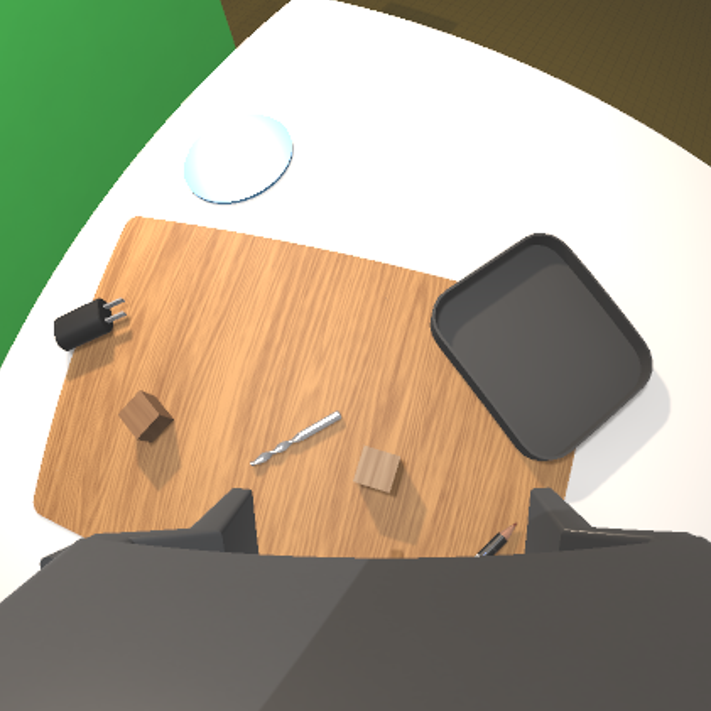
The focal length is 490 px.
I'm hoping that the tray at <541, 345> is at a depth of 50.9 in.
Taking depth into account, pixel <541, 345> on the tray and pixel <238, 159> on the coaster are 11.9 in apart.
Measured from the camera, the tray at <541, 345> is 13.6 in away.
